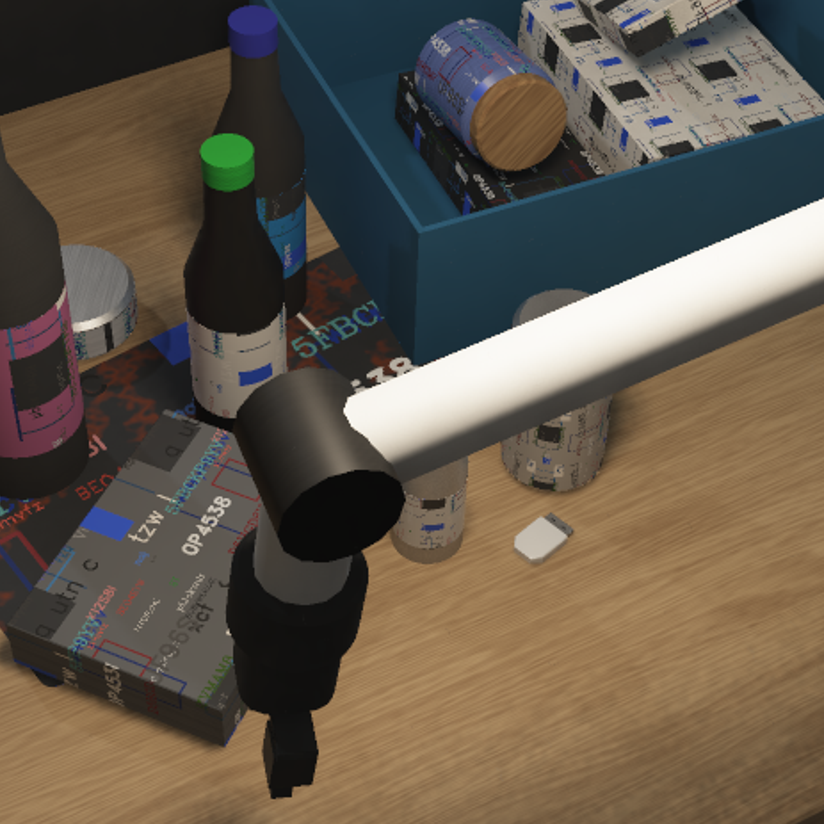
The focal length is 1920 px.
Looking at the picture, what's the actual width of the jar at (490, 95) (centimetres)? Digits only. 7.2
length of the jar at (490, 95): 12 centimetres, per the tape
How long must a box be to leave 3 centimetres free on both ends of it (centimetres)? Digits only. 18
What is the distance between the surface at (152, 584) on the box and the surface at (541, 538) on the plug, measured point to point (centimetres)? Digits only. 24.3
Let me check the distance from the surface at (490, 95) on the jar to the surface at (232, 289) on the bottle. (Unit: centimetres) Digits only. 26.5
